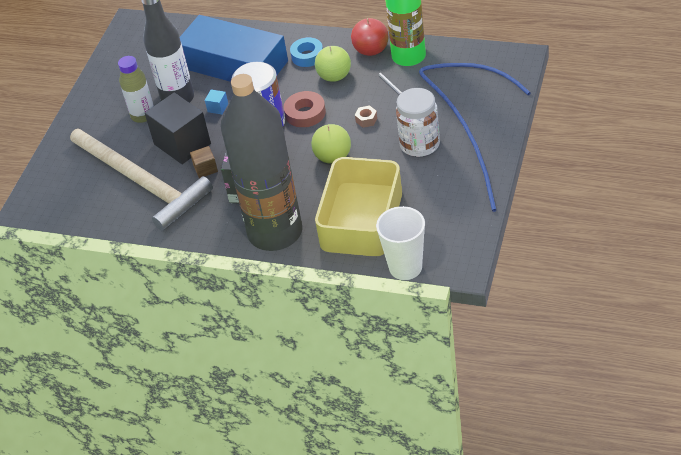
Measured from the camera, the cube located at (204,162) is 2.15m away.
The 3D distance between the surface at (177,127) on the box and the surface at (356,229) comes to 0.37m.
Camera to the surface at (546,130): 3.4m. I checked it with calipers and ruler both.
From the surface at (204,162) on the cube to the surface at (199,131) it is 0.07m.
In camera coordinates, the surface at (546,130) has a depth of 3.4m.
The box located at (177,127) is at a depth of 2.18m.
